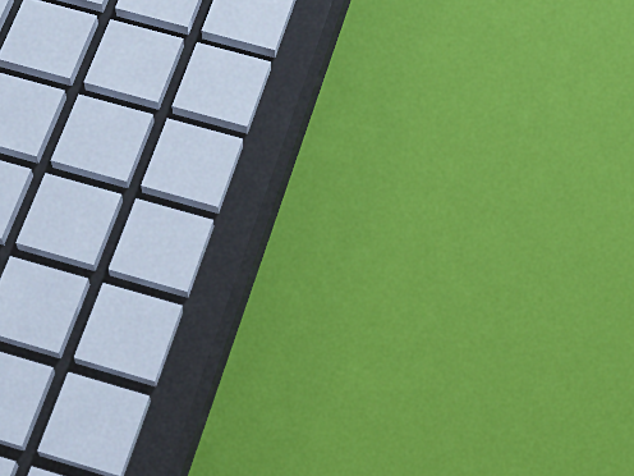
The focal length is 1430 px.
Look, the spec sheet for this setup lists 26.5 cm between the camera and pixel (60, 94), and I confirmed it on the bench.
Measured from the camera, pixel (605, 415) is 25.7 cm away.
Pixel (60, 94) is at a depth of 26.5 cm.
